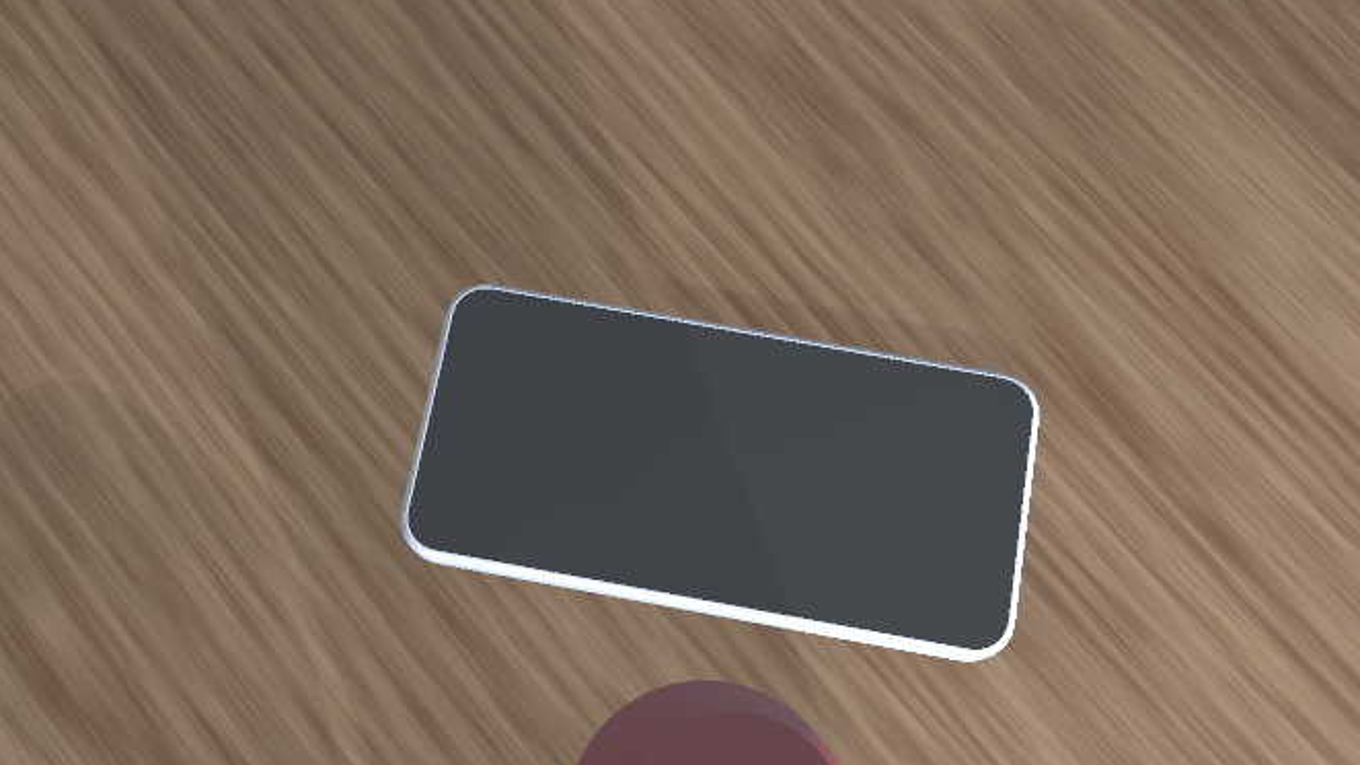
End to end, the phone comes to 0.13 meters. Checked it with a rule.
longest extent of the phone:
0.13 meters
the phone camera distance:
0.27 meters
